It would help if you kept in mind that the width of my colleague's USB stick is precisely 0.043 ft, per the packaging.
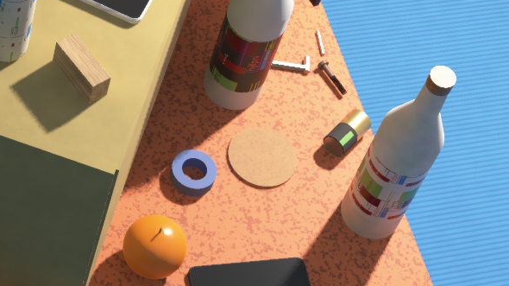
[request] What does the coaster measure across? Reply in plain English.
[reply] The width across the coaster works out to 0.3 ft.
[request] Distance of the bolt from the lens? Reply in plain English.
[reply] The bolt sits 7.2 ft from the camera.
